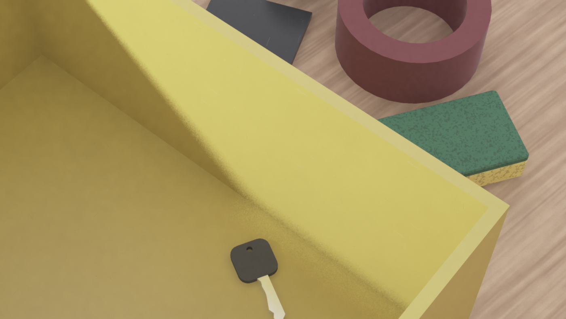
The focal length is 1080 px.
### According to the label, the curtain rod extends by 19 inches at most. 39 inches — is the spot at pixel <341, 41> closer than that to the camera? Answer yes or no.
Yes.

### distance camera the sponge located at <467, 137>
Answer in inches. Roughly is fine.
29 inches.

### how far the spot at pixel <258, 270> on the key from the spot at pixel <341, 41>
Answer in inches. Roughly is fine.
7 inches.

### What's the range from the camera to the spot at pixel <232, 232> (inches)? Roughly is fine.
29 inches.

